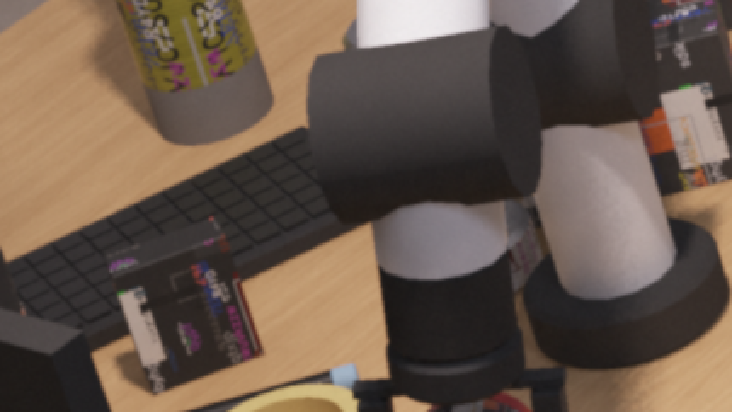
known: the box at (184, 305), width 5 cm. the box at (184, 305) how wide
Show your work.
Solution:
Real size = 5.0 cm (from the question)
Answer: 5.0 cm
